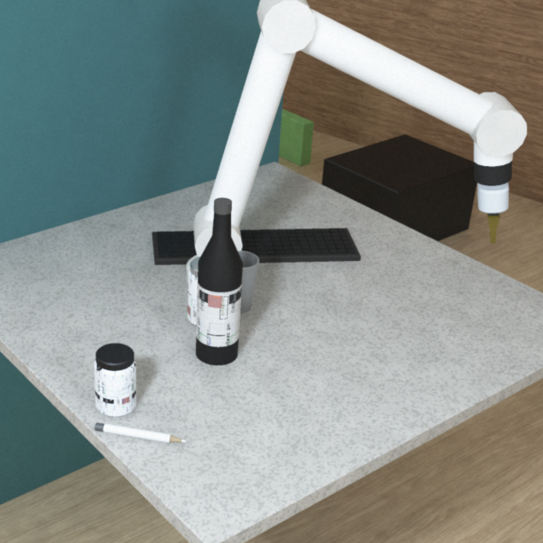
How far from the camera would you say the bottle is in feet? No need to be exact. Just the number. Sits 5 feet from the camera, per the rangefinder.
5
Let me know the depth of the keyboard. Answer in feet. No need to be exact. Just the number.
6
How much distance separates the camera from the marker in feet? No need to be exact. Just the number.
5
